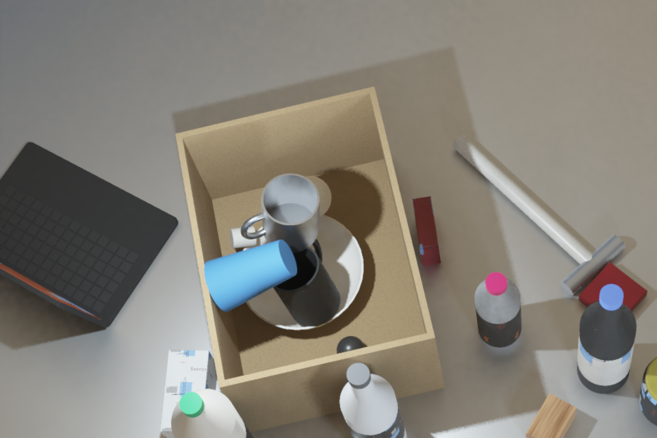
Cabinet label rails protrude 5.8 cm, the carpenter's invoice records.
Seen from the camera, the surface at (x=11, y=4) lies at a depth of 260 cm.
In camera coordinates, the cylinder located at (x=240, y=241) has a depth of 226 cm.
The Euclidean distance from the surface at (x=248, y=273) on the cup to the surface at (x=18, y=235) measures 51 cm.
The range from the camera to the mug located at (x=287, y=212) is 219 cm.
